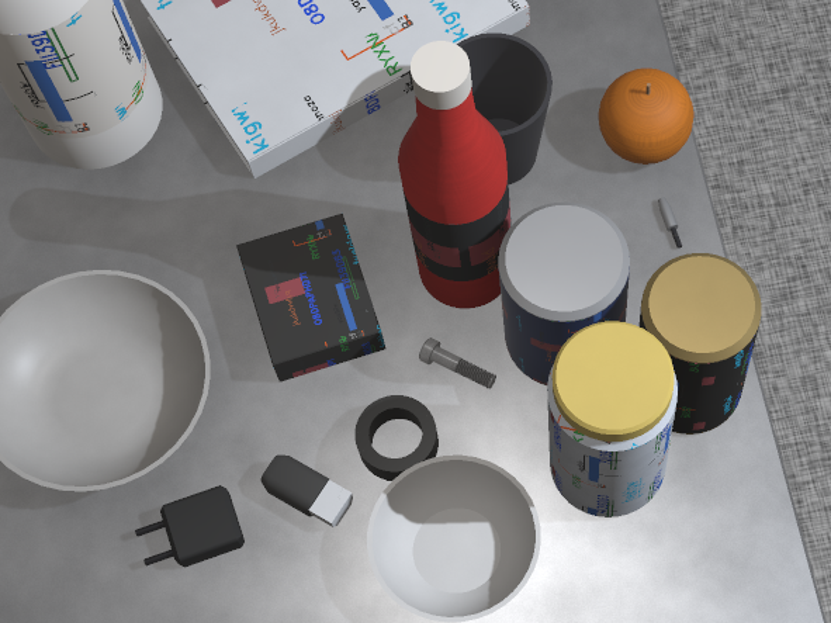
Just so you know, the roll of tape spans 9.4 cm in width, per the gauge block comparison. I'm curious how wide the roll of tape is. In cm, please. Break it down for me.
Real size = 9.4 cm (your figure)
There's nothing to calculate: the width is 9.4 cm.
